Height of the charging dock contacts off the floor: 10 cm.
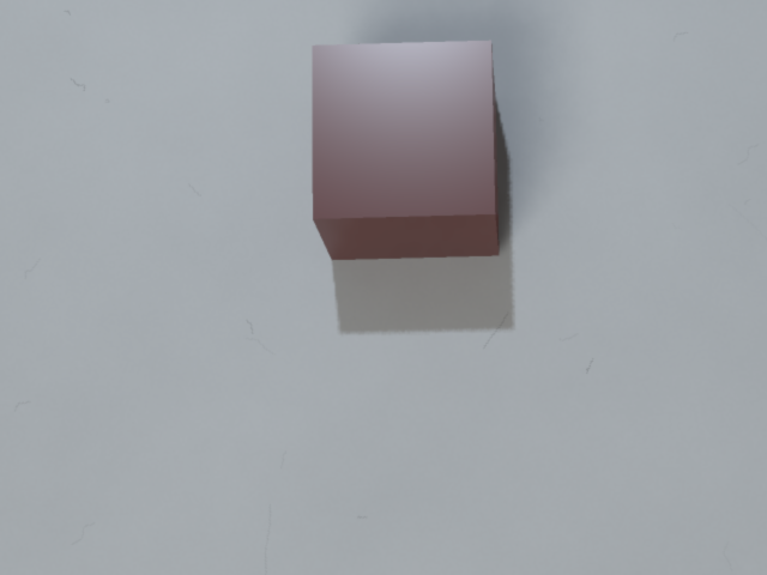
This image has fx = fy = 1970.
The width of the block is 4 cm.
